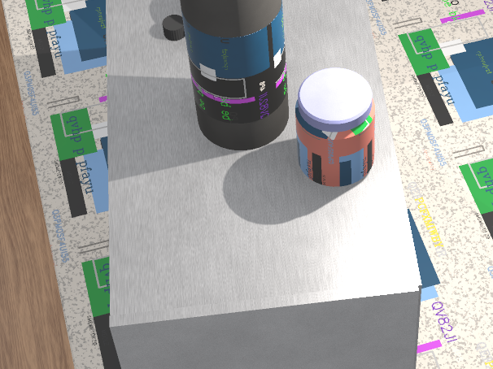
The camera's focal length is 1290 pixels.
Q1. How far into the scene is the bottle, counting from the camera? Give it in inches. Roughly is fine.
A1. roughly 42 in

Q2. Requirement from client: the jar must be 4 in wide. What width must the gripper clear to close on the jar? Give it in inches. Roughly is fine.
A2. roughly 3 in

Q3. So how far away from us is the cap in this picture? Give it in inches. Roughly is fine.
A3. roughly 51 in

